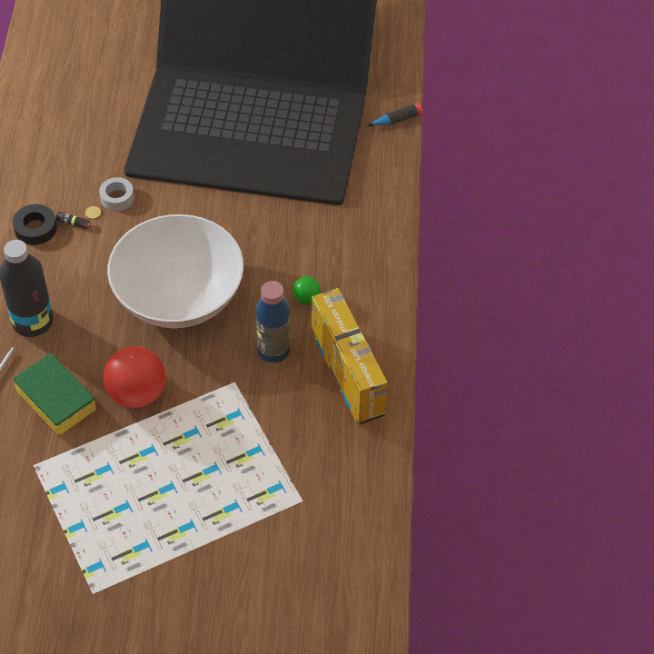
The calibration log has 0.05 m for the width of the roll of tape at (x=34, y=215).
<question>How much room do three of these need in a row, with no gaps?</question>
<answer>That comes to 0.15 m.</answer>
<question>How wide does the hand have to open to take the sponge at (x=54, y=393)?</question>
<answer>0.06 m</answer>
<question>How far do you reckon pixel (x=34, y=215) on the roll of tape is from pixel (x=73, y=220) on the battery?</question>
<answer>It comes to 0.05 m.</answer>
